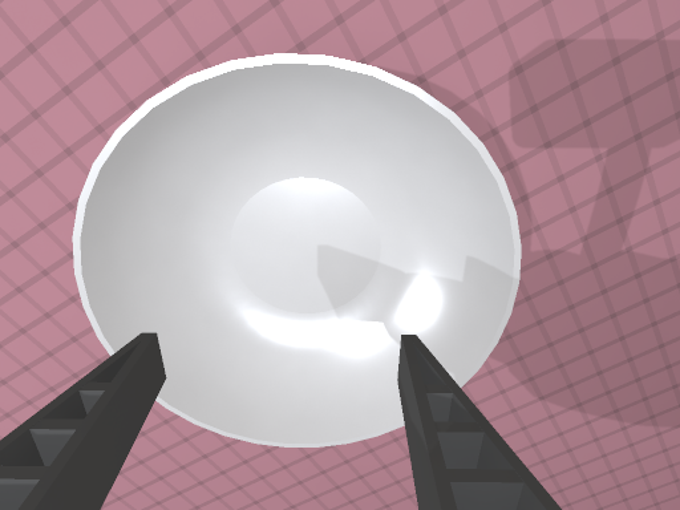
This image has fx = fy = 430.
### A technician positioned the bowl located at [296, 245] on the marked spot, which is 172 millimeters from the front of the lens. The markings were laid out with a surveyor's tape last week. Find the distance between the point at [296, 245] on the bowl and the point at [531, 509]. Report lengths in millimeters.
127

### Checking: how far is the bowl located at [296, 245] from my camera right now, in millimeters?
172

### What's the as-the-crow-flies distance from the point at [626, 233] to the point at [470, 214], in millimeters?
80

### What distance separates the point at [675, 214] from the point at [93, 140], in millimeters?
229

